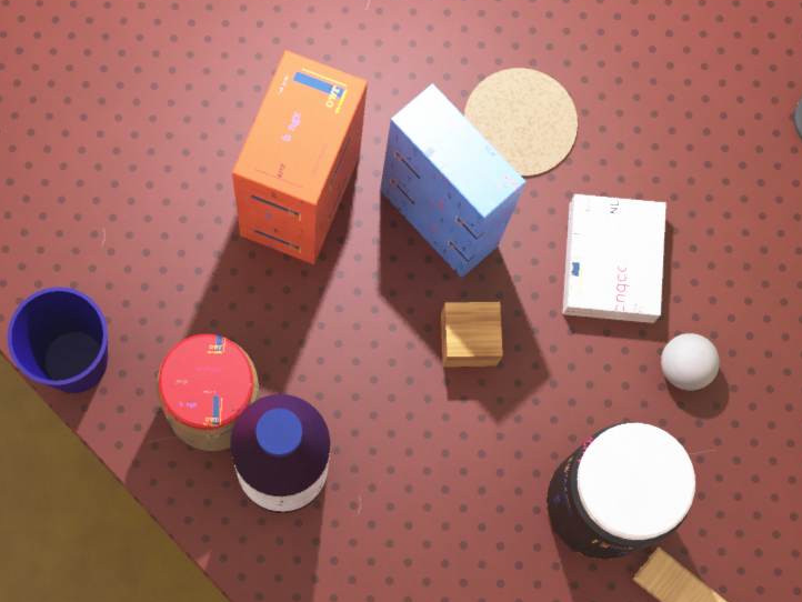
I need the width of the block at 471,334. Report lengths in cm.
Approx. 4.4 cm
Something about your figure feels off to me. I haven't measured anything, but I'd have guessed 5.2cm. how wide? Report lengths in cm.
Approx. 4.4 cm
